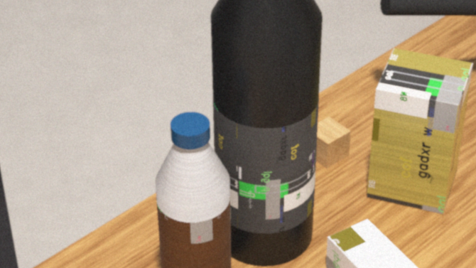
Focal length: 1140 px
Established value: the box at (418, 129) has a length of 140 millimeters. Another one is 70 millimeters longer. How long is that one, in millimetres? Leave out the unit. 210
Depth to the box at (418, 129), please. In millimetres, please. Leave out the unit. 991
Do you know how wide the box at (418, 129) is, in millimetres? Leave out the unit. 78
